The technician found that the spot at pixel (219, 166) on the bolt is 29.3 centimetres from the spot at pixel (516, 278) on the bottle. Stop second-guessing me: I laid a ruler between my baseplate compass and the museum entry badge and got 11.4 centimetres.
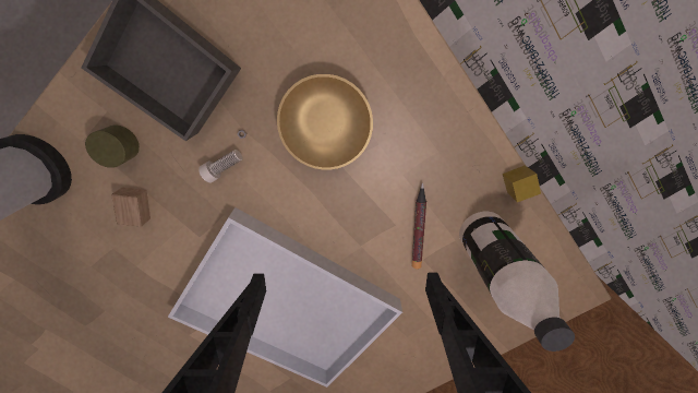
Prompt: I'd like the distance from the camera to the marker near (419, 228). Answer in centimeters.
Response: ~37 cm

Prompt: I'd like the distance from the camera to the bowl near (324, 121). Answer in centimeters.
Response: ~32.6 cm

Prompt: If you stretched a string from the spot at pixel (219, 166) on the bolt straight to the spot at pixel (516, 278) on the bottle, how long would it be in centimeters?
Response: 29.3 cm

